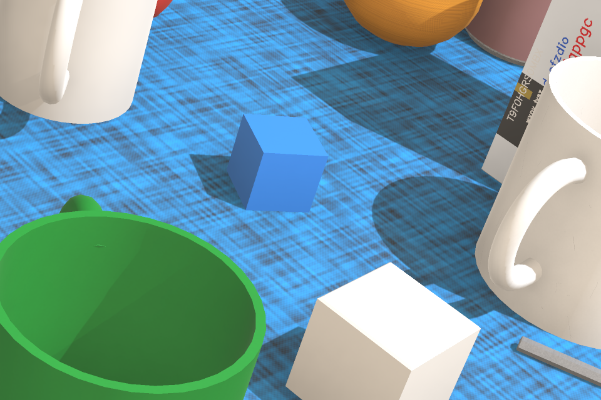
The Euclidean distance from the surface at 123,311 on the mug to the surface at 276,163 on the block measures 15.2 centimetres.
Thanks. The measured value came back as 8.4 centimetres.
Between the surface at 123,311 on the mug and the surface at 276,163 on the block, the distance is 8.4 centimetres.
